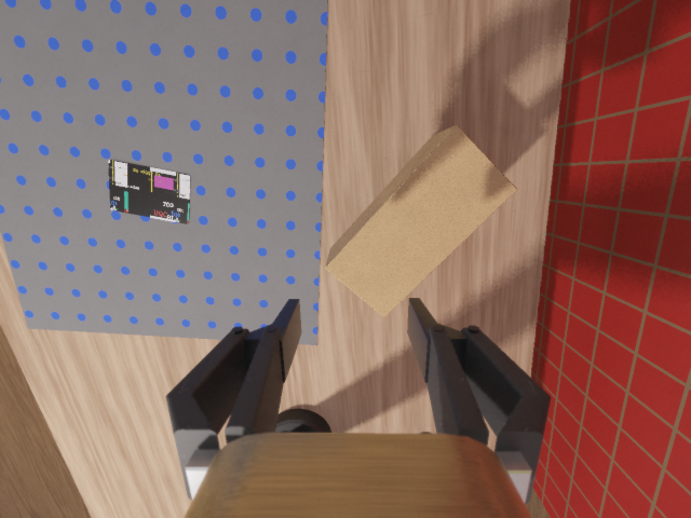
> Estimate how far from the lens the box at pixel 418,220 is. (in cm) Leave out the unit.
24.5
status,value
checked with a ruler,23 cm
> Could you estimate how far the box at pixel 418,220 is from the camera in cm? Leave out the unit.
23
